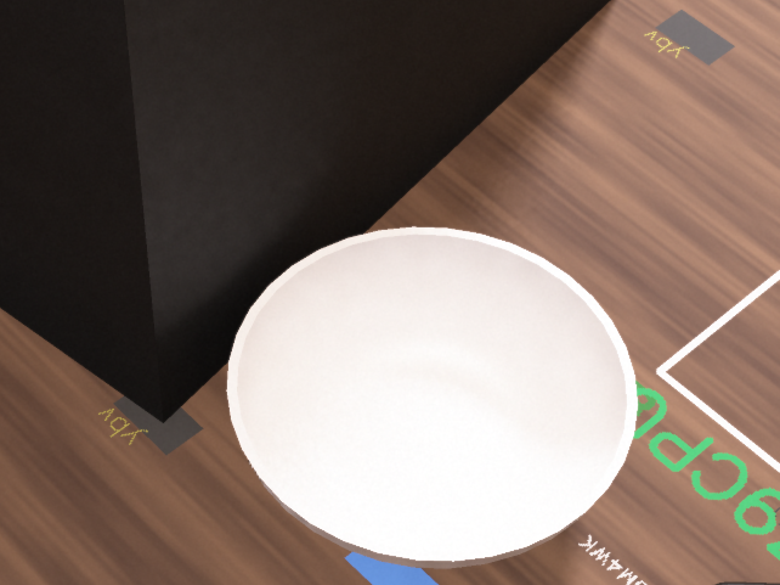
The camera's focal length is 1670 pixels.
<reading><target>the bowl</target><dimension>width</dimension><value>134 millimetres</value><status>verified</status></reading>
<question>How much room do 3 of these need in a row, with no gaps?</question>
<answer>402 millimetres</answer>
